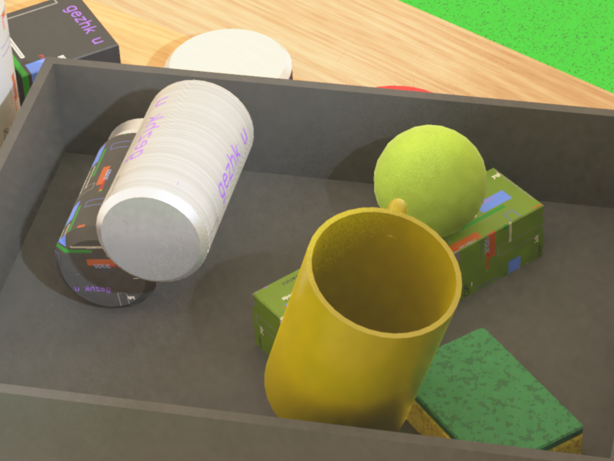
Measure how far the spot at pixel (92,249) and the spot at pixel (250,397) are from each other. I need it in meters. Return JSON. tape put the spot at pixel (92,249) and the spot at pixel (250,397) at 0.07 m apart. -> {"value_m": 0.07}
